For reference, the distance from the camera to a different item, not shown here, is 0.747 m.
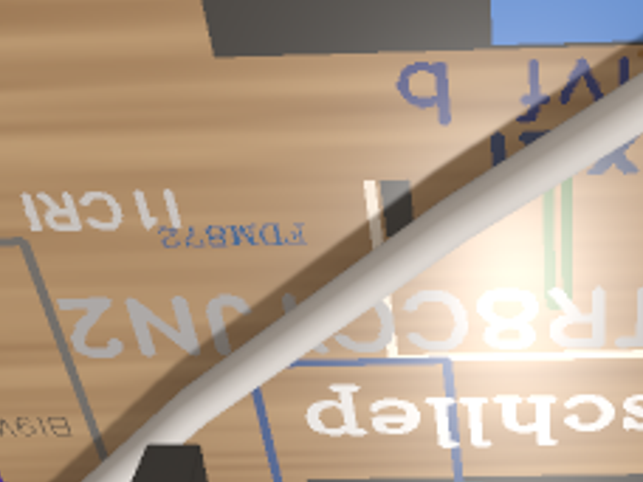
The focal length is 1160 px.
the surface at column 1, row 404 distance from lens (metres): 0.202
